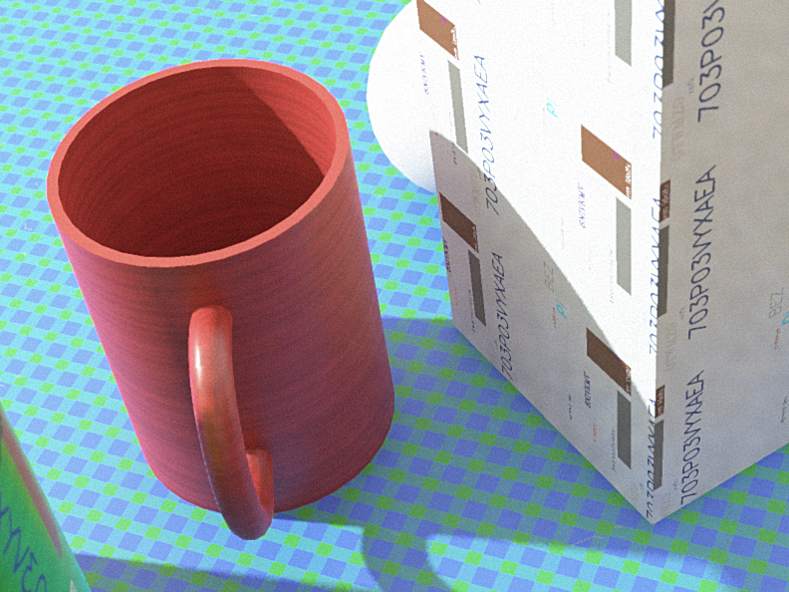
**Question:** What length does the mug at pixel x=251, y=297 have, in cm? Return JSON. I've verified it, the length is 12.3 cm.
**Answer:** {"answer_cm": 12.3}

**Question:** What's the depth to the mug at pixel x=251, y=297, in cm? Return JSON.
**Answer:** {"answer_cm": 36.5}

